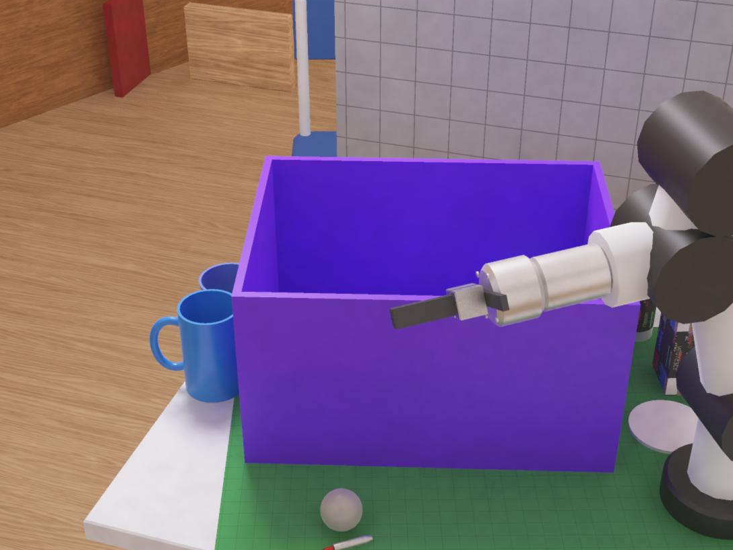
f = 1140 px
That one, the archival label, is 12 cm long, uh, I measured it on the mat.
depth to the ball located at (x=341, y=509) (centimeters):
113
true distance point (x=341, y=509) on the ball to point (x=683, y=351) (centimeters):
45
